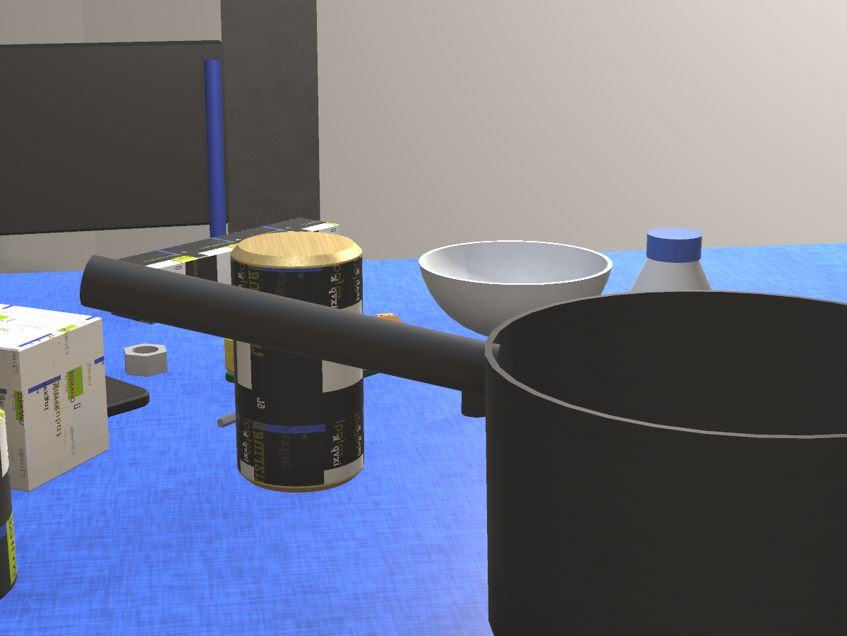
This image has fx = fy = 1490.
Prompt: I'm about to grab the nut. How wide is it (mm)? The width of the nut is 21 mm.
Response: 21 mm wide.

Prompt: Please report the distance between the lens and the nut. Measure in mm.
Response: The depth is 760 mm.

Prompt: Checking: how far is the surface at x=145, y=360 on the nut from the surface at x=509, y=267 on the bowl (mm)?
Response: Straight line: 239 mm.

